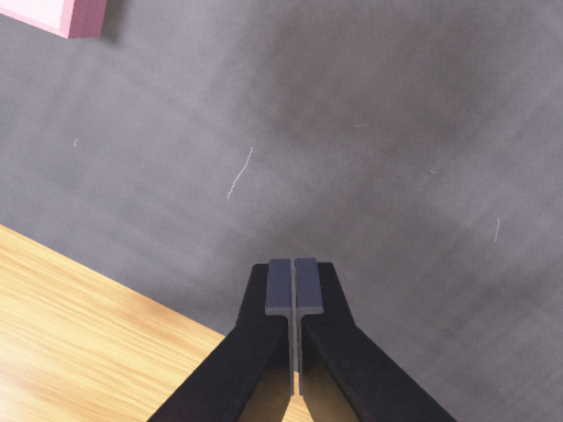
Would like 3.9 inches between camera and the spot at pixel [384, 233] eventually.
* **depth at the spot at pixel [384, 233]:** 4.9 inches
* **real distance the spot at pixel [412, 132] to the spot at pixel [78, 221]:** 3.9 inches
